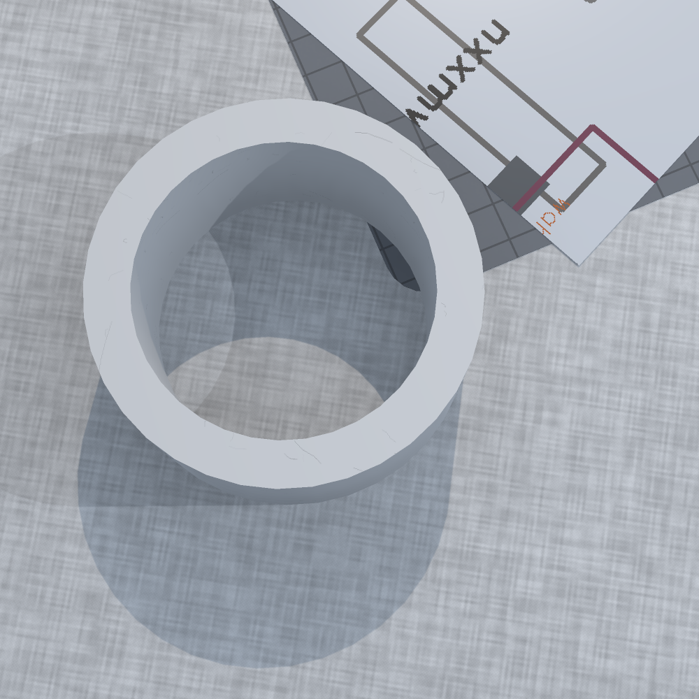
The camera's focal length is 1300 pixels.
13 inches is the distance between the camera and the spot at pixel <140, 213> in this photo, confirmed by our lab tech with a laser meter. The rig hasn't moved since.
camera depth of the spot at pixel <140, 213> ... 13 inches.
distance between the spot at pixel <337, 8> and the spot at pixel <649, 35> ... 3.7 inches.
